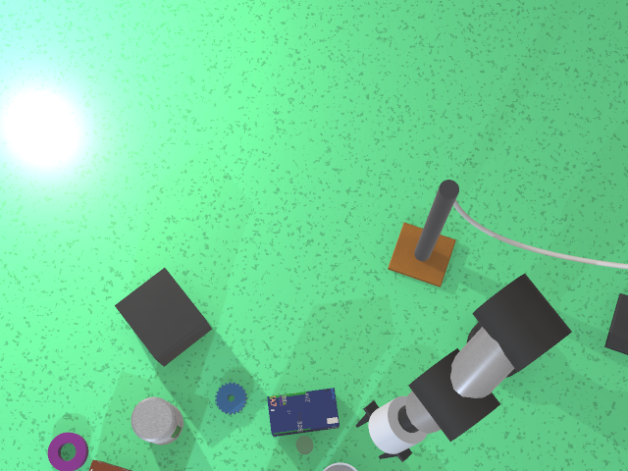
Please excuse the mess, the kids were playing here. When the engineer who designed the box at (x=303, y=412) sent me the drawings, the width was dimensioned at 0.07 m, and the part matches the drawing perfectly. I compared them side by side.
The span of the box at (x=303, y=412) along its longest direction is 0.12 m.
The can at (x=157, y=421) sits 1.67 m from the camera.
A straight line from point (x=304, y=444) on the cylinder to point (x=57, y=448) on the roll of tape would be 0.46 m long.
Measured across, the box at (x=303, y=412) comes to 0.07 m.
